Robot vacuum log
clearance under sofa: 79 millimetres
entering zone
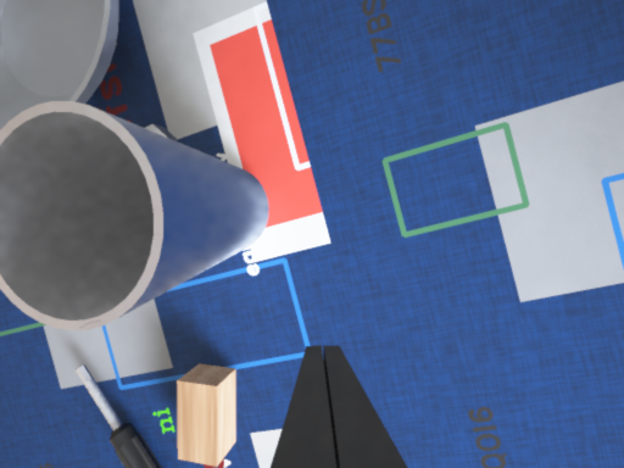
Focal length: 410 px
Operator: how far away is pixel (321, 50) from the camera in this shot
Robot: Around 203 millimetres
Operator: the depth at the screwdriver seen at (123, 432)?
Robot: Around 238 millimetres
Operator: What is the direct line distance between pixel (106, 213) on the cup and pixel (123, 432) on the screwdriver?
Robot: Around 143 millimetres
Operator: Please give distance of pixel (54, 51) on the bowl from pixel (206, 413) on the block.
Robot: Around 221 millimetres
